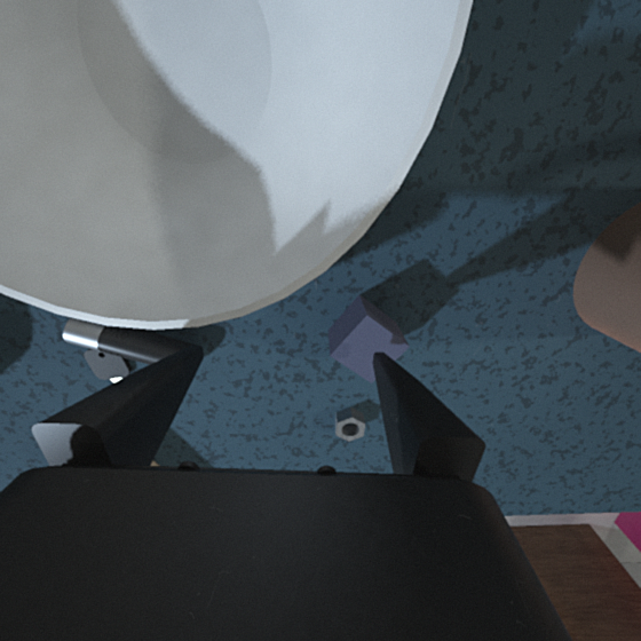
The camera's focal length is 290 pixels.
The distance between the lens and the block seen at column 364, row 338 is 0.143 metres.
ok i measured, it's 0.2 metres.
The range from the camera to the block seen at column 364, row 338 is 0.2 metres.
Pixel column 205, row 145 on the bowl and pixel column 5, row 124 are 0.101 metres apart.
